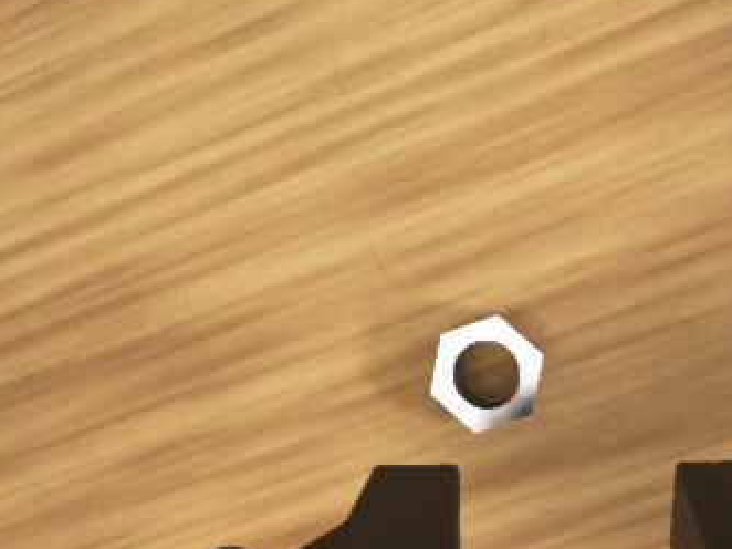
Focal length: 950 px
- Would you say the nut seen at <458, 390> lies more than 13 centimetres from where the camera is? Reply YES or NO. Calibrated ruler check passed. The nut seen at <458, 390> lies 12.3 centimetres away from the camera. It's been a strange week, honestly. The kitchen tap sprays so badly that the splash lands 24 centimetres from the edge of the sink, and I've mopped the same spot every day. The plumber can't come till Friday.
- NO
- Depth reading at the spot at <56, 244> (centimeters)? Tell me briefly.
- That's 14.5 centimetres.
